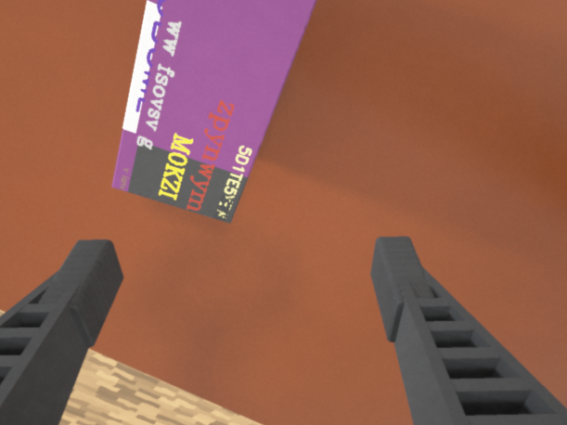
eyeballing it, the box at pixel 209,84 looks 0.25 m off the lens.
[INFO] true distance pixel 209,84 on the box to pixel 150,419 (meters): 2.28
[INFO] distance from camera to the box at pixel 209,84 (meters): 0.18
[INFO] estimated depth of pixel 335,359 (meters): 0.42
